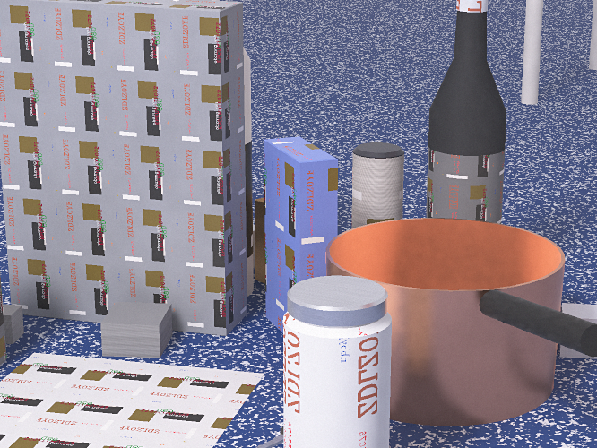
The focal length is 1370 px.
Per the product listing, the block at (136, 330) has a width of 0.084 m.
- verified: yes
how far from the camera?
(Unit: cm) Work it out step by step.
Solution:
Physical span = 8.4 cm (your figure)
Edges: (101, 329), (171, 329)
Apparent span = 171 - 101 = 70 px
Depth = focal length * physical span / apparent span = 1370 * 8.4 / 70 = 164.4 cm
